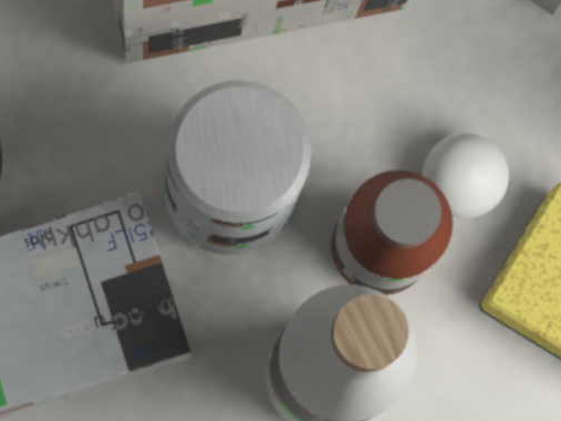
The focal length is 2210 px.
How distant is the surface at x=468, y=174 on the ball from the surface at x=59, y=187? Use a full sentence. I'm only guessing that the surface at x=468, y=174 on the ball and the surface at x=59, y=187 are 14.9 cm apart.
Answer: Going straight from the surface at x=468, y=174 on the ball to the surface at x=59, y=187 covers 20.7 cm.
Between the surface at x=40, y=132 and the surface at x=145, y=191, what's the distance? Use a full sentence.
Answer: The vector from the surface at x=40, y=132 to the surface at x=145, y=191 has a length of 6.2 cm.
